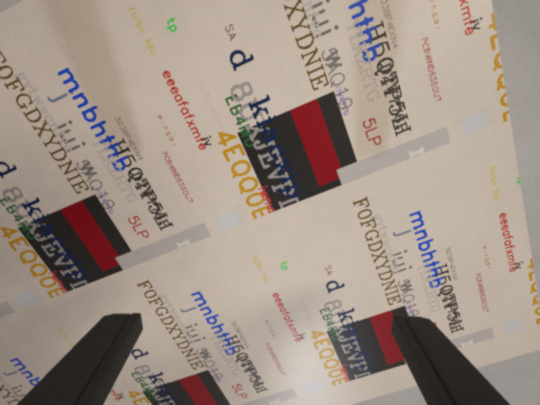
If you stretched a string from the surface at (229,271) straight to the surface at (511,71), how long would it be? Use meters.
0.107 meters
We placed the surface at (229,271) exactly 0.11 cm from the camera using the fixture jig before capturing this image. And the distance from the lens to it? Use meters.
About 0.114 meters, going by the photo. Is 0.11 cm a typo?
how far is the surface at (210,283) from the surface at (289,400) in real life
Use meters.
0.066 meters
